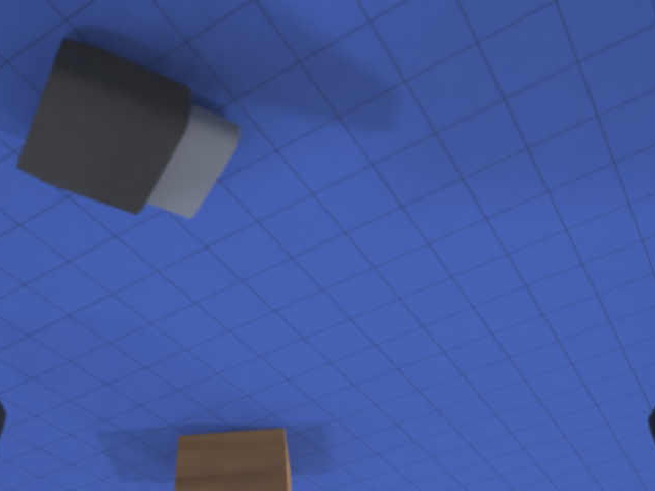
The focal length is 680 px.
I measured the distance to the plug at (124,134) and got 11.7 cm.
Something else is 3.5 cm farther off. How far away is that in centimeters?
15.2 cm.
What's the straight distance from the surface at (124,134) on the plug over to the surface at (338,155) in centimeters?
Roughly 4.5 cm.
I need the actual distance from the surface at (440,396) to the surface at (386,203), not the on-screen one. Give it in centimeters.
Roughly 8.6 cm.
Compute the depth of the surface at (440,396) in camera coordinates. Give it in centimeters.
Roughly 21.2 cm.
